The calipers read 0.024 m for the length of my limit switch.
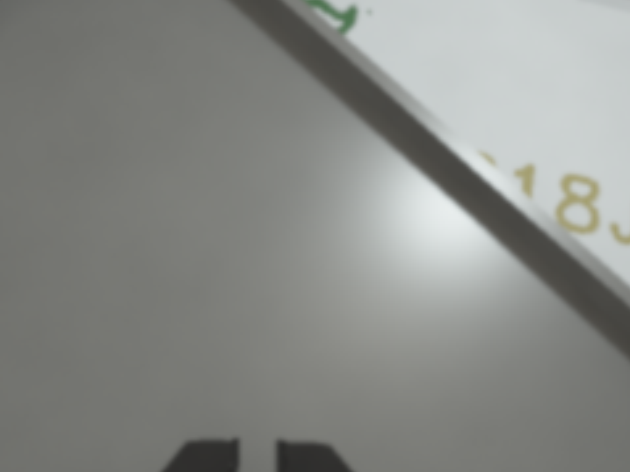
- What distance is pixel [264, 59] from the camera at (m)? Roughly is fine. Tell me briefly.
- Pixel [264, 59] is at a depth of 0.2 m.
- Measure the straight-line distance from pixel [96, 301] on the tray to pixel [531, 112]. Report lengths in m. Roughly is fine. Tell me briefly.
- From pixel [96, 301] on the tray to pixel [531, 112] it is 0.13 m.
